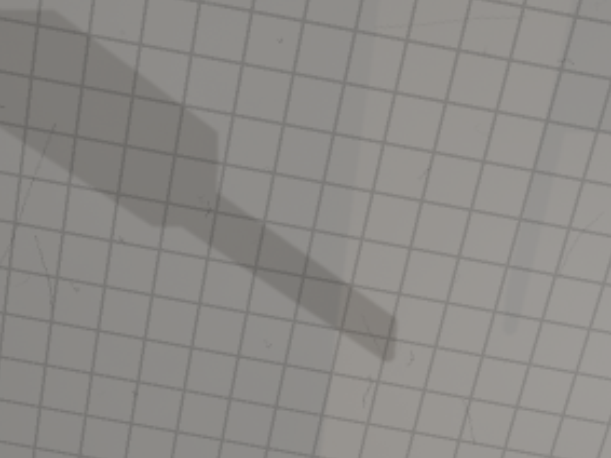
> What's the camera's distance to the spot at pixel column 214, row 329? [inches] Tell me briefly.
About 8.4 in from the camera.
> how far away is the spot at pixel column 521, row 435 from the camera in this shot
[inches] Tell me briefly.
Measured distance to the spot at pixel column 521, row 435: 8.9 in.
The stated value is 8.9 in.
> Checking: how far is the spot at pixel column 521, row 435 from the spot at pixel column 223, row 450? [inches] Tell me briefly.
It comes to 3.3 in.
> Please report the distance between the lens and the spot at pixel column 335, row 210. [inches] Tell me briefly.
8.1 in from the camera.
